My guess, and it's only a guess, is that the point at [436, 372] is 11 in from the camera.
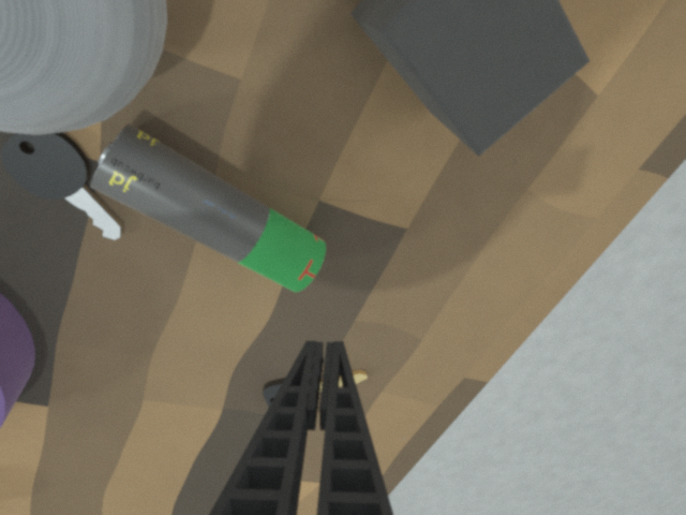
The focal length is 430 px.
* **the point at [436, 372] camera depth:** 8.4 in
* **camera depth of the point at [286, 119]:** 5.3 in
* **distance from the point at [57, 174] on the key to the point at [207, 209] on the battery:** 1.9 in
